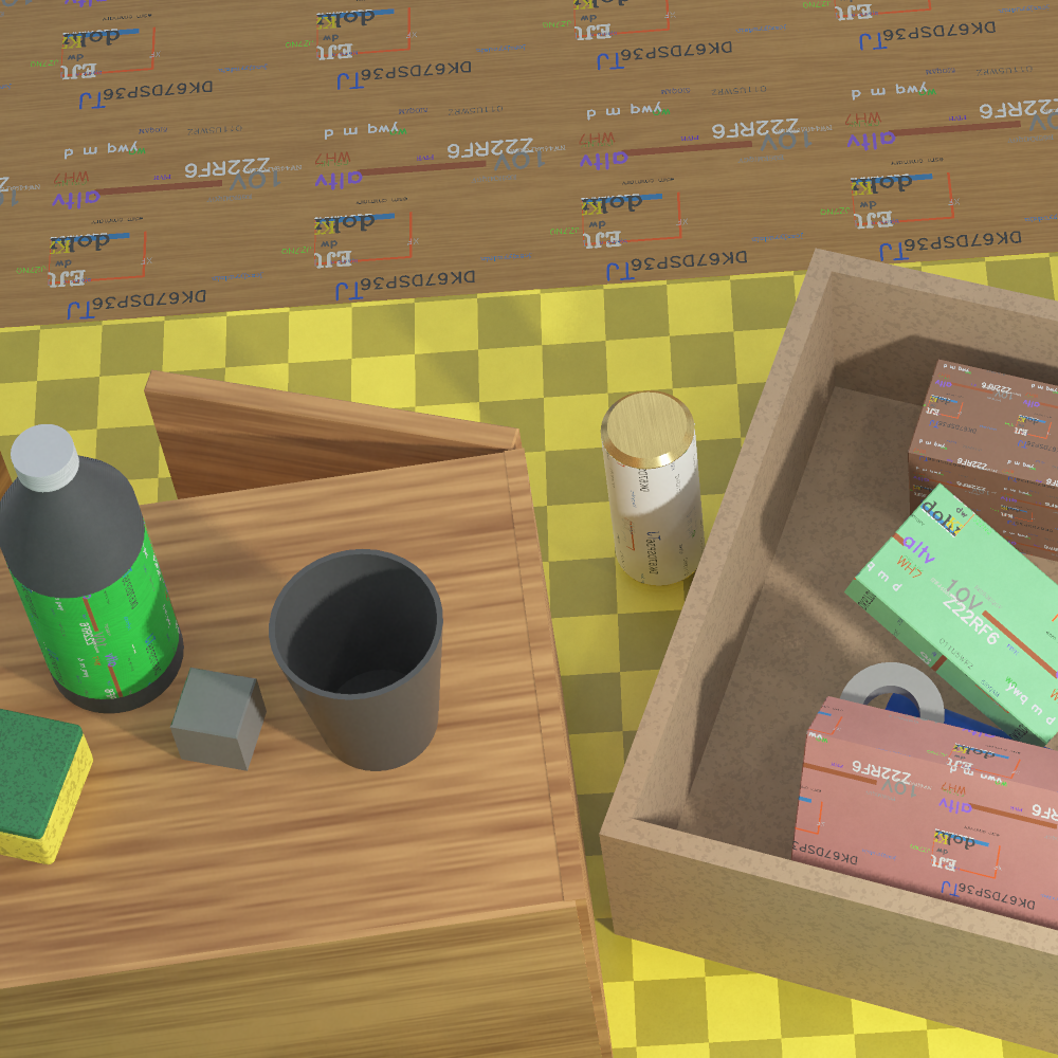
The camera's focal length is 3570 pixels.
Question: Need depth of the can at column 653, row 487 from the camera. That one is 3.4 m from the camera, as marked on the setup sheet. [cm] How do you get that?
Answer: Depth: about 340.0 cm (from the question)
No estimate is needed, so the answer is 340.0 cm.
